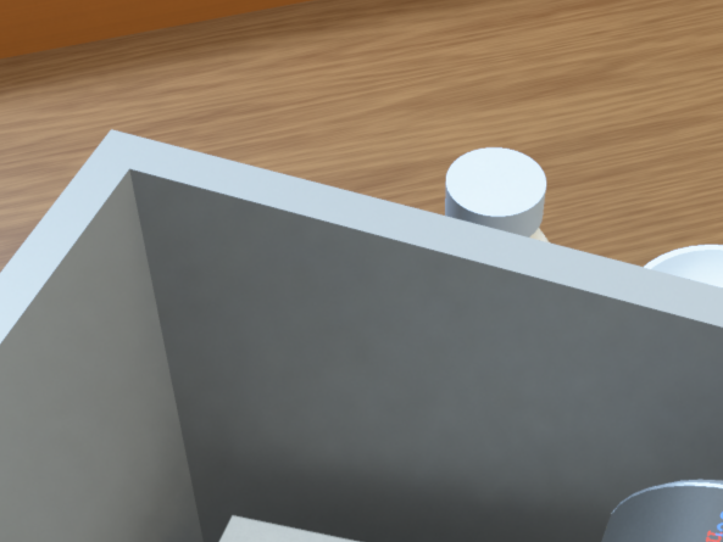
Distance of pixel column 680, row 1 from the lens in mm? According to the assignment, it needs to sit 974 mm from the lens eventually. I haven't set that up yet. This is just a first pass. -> about 777 mm
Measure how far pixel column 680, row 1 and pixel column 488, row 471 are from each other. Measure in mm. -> about 452 mm
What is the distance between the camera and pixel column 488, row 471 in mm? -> about 406 mm
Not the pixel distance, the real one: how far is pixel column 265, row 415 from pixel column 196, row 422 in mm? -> about 31 mm
